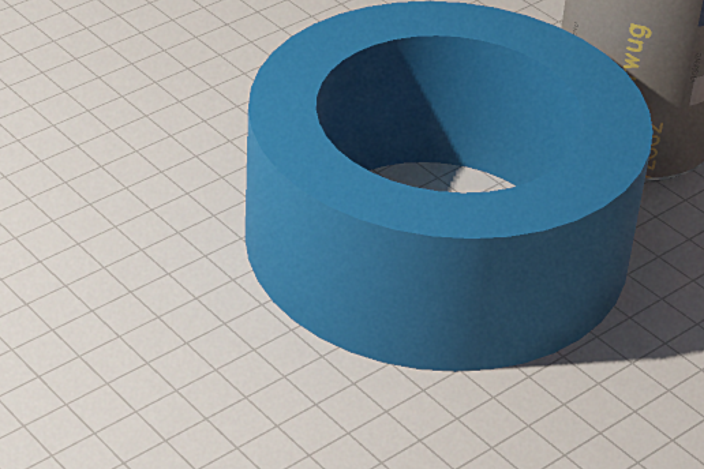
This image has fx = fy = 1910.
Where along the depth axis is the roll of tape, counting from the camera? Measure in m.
0.502m

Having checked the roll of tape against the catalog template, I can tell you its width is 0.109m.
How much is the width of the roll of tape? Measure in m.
0.109m

